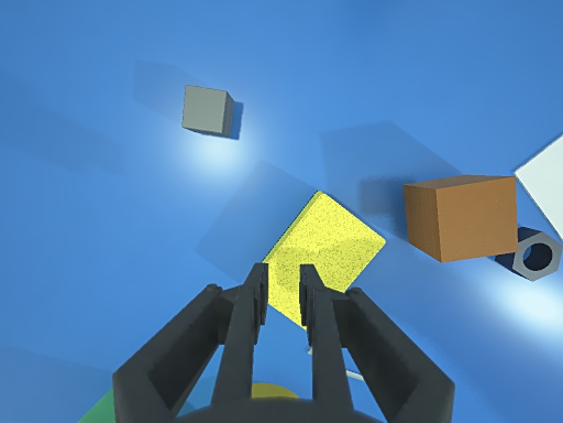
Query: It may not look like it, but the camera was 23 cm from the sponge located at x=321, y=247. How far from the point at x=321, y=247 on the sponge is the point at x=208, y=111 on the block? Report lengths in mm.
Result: 145 mm
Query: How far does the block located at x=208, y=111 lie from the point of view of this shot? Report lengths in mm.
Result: 219 mm
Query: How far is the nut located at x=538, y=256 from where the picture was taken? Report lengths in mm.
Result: 258 mm
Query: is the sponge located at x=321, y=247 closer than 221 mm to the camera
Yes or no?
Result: No
